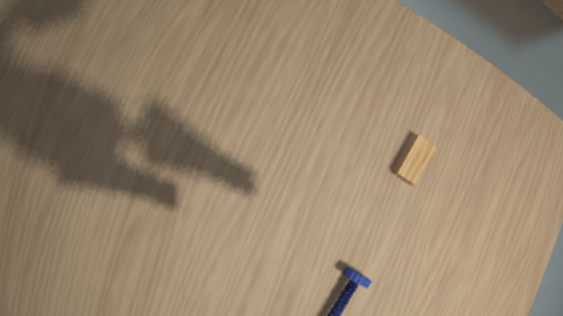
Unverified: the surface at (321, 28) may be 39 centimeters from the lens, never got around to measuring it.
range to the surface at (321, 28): 35.4 centimeters
